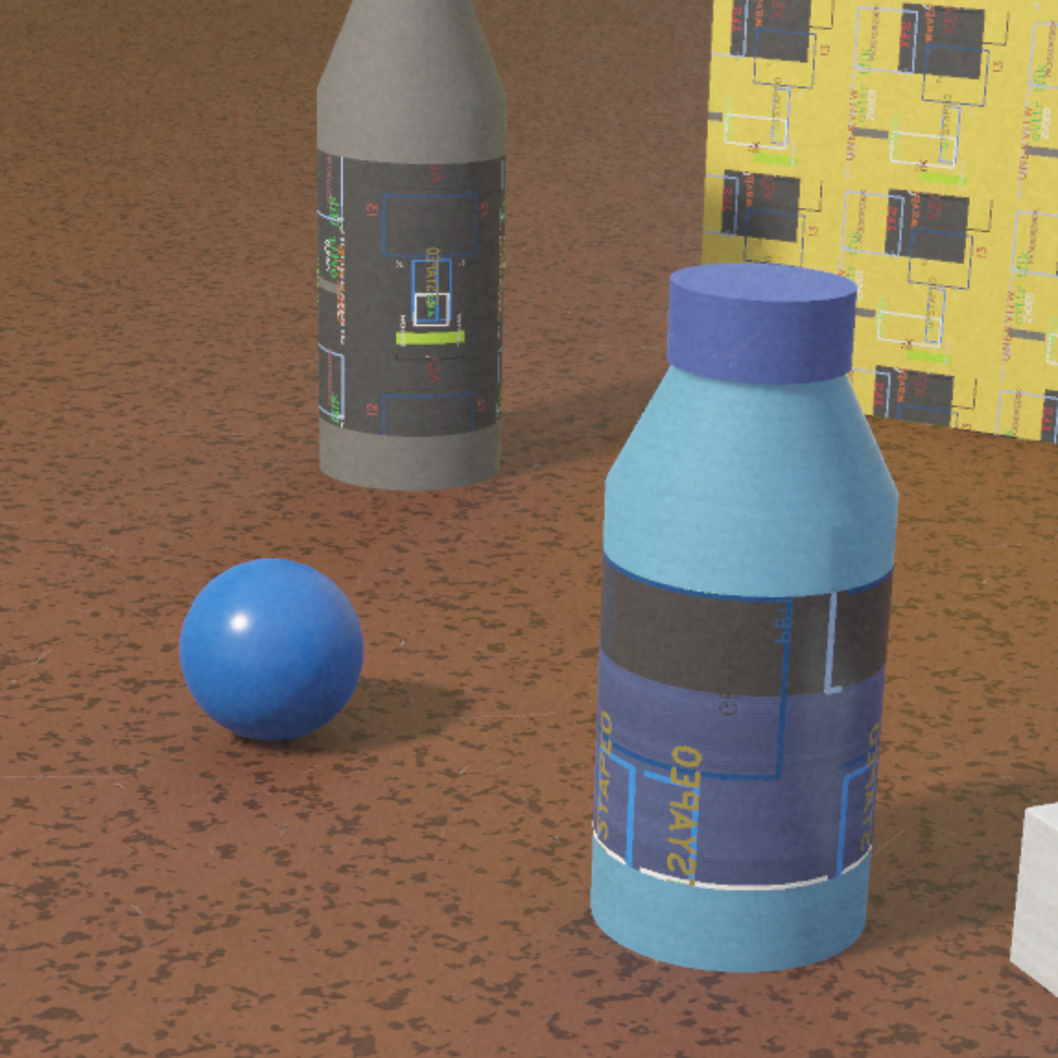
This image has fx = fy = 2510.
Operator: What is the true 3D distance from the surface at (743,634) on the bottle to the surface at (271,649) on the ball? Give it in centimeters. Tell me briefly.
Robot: About 12.4 cm.
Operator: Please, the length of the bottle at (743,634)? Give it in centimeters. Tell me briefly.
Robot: I'd say 11.6 cm.
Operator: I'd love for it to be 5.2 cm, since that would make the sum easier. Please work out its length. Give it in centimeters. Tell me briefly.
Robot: It's about 11.6 cm long.
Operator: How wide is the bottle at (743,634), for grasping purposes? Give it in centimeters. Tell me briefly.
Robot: That'd be about 4.7 cm.
